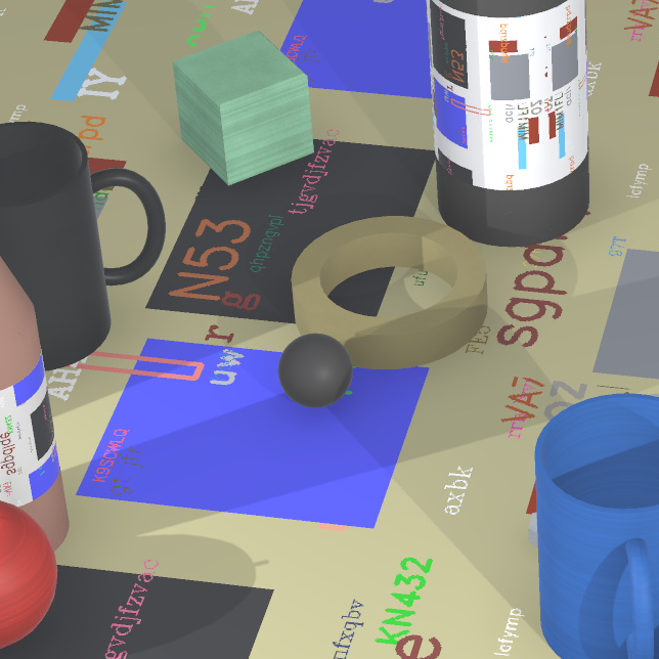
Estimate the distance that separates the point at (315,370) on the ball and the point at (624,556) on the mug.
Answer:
~0.26 meters
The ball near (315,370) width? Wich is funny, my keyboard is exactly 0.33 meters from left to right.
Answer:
~0.04 meters
